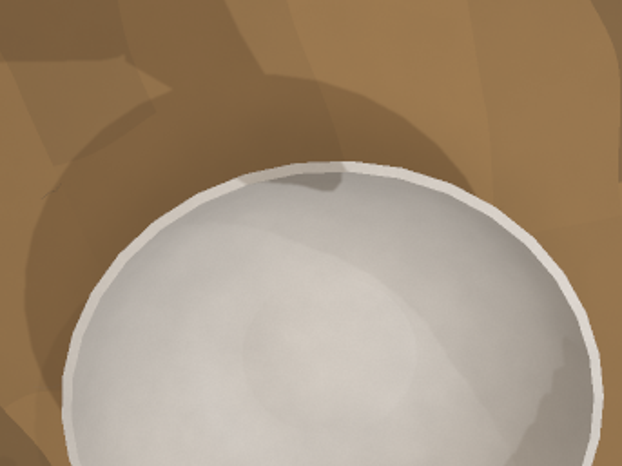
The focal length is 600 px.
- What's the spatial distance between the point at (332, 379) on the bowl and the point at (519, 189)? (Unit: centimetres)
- Taking depth into account, the point at (332, 379) on the bowl and the point at (519, 189) are 10.1 centimeters apart.
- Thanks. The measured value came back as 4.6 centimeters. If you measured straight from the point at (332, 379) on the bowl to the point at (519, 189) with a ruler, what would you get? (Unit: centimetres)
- The straight-line distance between the point at (332, 379) on the bowl and the point at (519, 189) is 4.6 centimeters.
